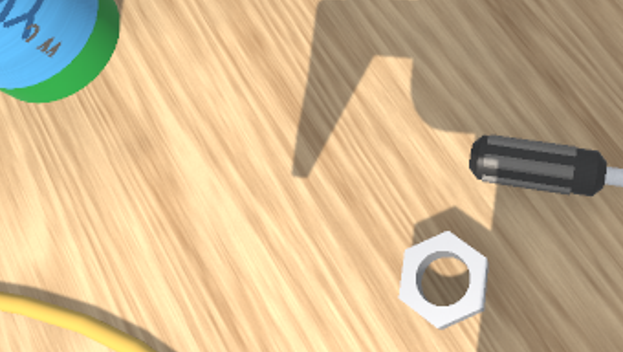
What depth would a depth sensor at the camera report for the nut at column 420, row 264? 0.204m
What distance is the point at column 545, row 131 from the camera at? 0.214m
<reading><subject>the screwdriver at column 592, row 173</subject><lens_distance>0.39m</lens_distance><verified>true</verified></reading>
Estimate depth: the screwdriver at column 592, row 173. 0.39m
